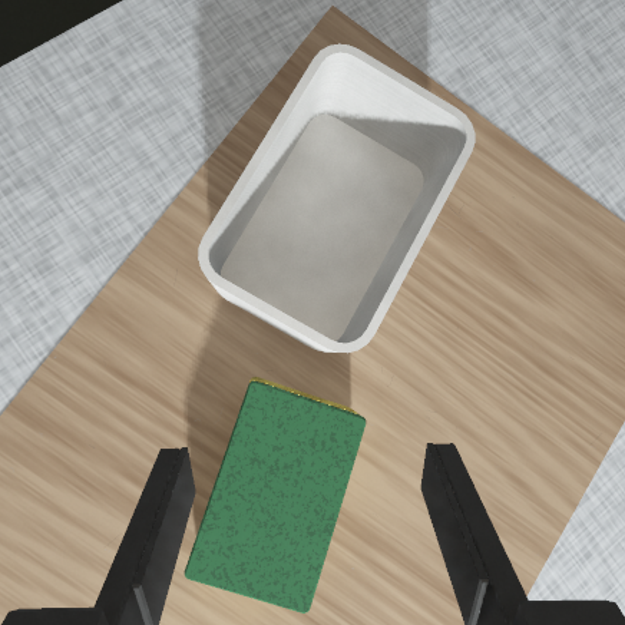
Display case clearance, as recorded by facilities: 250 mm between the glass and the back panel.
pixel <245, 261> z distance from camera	235 mm
